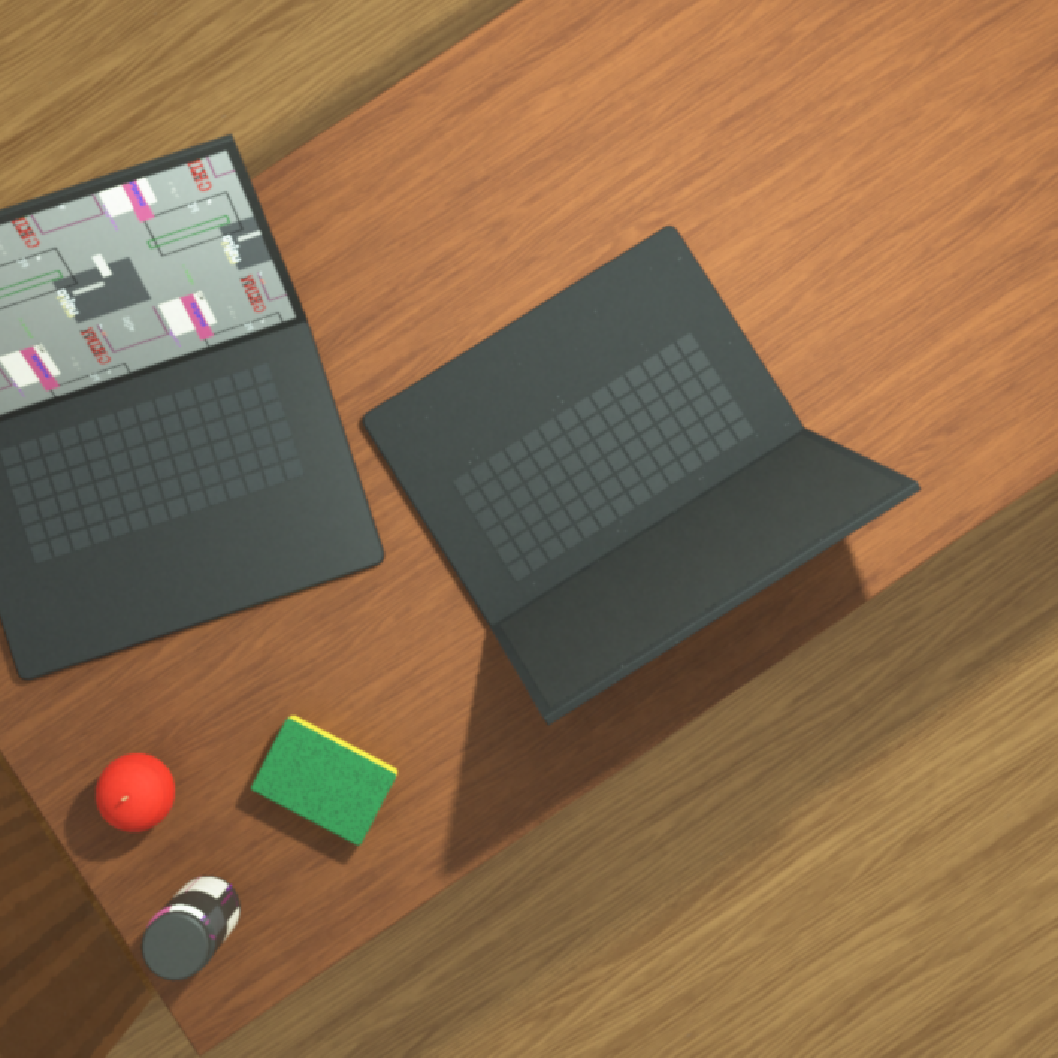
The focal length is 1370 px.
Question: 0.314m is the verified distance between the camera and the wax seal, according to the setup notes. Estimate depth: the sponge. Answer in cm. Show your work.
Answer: Physical size ≈ 11.3 cm
Edges: (269, 750), (379, 808)
Apparent size = √((379 - 269)² + (808 - 750)²) = 124 px
Distance = focal length · physical size / apparent size = 1370 · 11.3 / 124 = 124.8 cm
